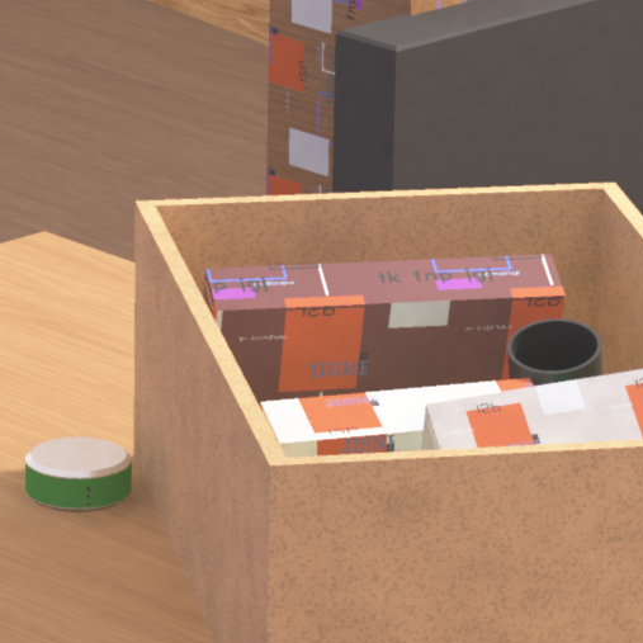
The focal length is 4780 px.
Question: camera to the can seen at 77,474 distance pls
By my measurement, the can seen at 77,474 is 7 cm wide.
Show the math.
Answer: Physical size ≈ 7.0 cm (your figure)
Opposite edges: (25, 474), (131, 474)
Apparent size = 131 - 25 = 106 px
Depth = focal length × physical size / apparent size = 4780 × 7.0 / 106 = 315.7 cm
